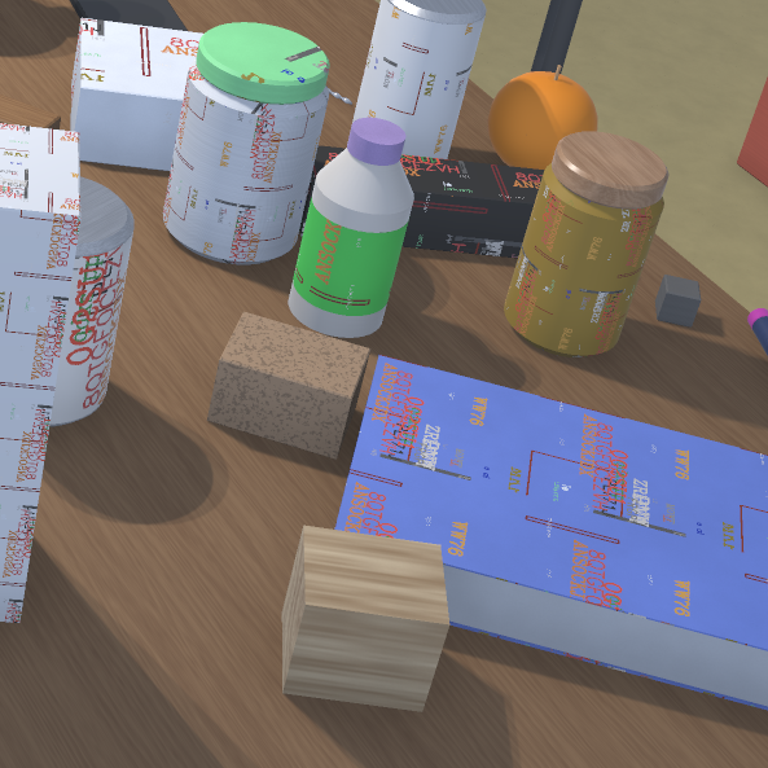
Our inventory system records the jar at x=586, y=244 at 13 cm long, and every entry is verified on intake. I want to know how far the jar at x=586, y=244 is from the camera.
approx. 106.7 cm
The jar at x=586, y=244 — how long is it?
13 cm
